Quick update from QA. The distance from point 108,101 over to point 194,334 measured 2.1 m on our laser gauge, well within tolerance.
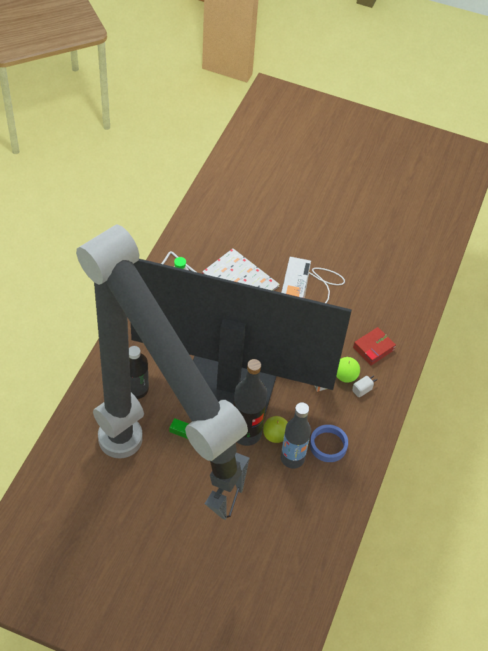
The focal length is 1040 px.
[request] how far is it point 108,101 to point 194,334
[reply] 2.1 m
